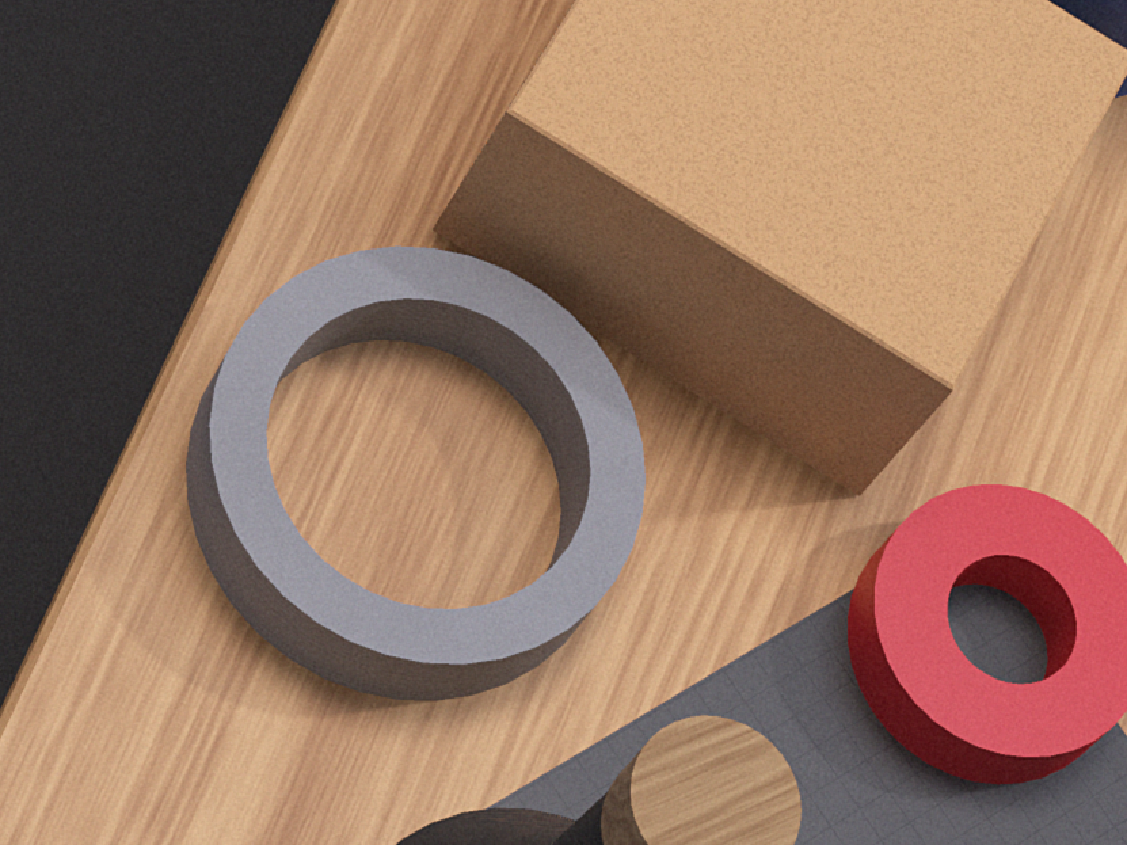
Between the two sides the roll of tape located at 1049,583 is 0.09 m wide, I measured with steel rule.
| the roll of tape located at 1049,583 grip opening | 0.09 m |
